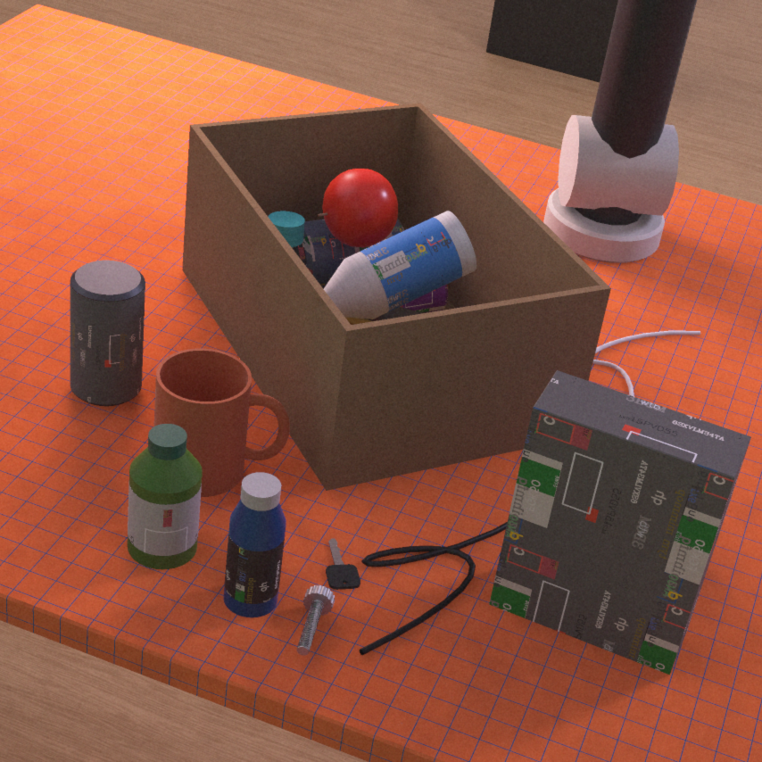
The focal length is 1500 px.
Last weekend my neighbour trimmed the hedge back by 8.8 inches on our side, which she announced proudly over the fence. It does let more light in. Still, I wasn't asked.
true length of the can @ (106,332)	5.2 inches
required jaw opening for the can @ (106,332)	2.5 inches
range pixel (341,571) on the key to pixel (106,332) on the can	12 inches
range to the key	48.7 inches
